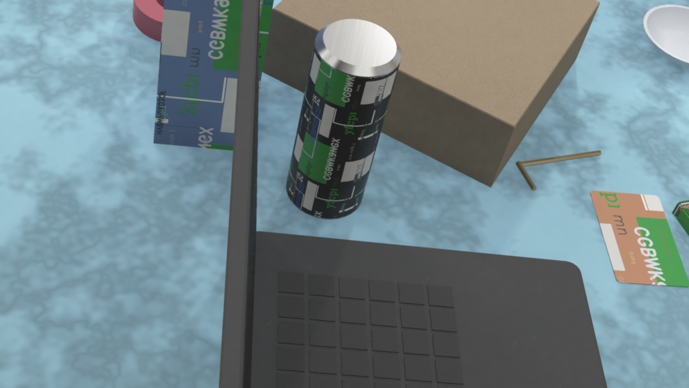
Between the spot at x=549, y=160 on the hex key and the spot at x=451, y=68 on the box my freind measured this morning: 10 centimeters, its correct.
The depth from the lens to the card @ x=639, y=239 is 72 centimeters.
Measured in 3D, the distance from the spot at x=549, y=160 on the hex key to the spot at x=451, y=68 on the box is 10 centimeters.
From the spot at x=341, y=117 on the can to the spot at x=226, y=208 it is 11 centimeters.
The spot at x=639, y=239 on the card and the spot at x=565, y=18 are 17 centimeters apart.
